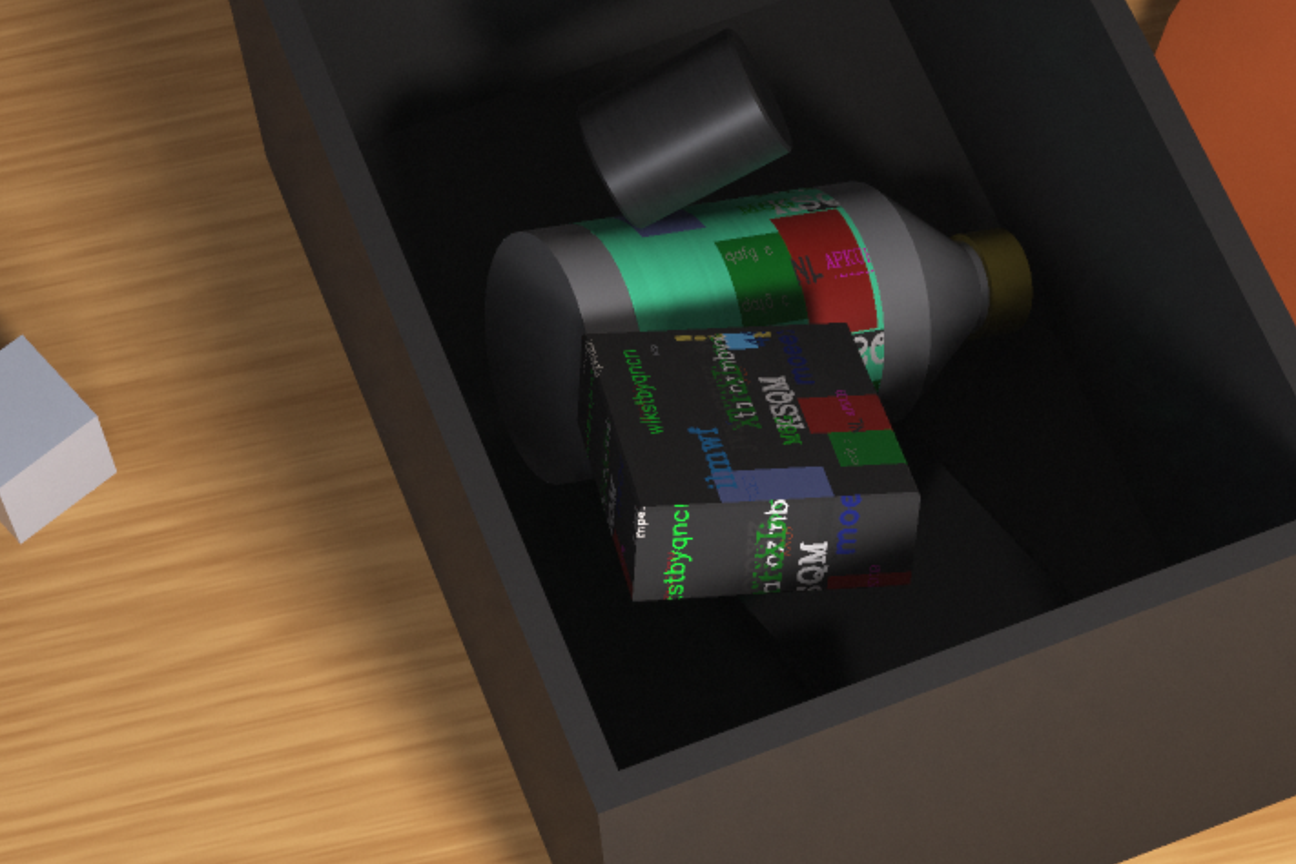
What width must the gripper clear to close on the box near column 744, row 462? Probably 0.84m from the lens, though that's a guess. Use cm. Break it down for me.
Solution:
Depth ≈ 95.1 cm
Edge pixels: (594, 468), (901, 450)
Span in the image = √((901 - 594)² + (468 - 450)²) = 308 px
Focal length ≈ 3830 px
Physical span = depth · span in the image / focal length = 95.1 · 308 / 3830 = 7.6 cm
